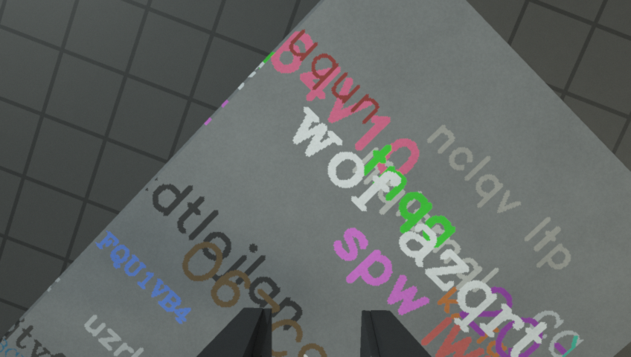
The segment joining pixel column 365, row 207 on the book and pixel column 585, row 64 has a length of 8.5 cm.
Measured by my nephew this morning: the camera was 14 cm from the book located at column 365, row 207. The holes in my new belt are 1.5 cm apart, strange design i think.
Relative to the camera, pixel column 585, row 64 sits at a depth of 15.5 cm.
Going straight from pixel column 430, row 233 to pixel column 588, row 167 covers 4.8 cm.
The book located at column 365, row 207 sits 14 cm from the camera.
